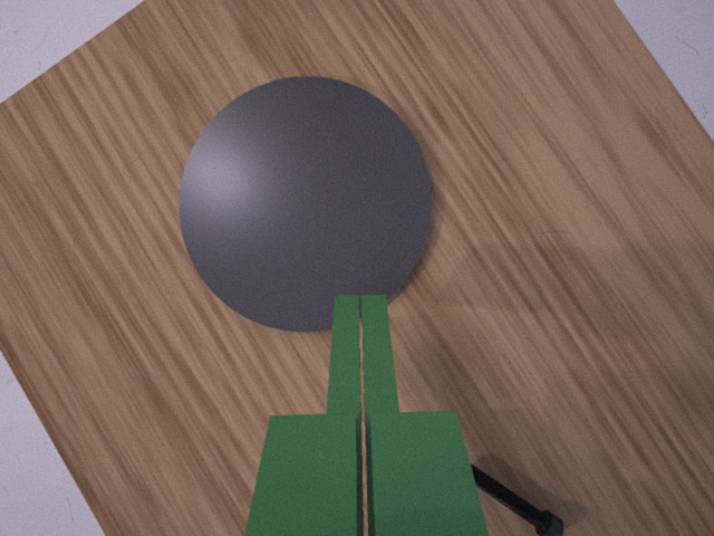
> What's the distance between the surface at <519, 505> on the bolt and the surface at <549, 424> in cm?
3.1 cm
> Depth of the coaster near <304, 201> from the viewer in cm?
15.8 cm
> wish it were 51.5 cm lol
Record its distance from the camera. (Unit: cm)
15.8 cm
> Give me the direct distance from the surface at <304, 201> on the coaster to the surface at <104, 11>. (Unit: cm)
11.9 cm
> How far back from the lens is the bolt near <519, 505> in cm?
14.6 cm
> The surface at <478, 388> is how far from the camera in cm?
15.5 cm
